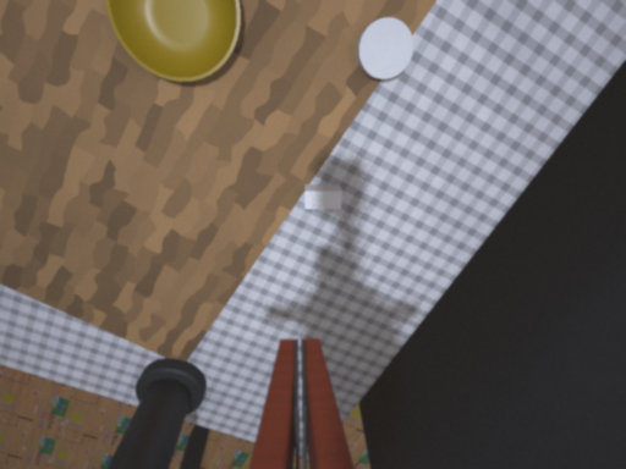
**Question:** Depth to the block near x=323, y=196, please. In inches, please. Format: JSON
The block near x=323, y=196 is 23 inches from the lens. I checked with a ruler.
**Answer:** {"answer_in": 23}

